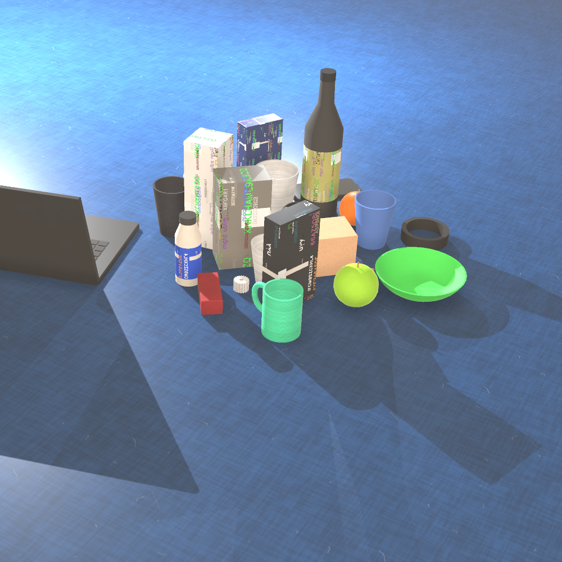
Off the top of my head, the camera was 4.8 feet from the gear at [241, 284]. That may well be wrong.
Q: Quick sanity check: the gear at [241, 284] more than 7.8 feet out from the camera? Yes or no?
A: no
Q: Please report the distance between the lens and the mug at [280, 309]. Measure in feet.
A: The depth is 5.1 feet.
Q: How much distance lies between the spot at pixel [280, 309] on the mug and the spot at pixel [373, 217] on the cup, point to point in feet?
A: Close to 1.1 feet.
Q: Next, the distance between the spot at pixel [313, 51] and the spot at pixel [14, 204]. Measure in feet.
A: About 4.6 feet.
